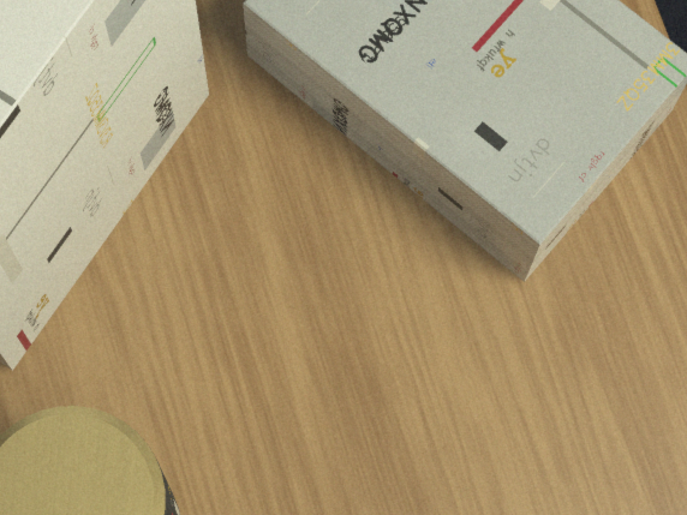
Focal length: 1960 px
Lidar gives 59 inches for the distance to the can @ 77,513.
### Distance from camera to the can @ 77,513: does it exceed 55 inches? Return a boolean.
true

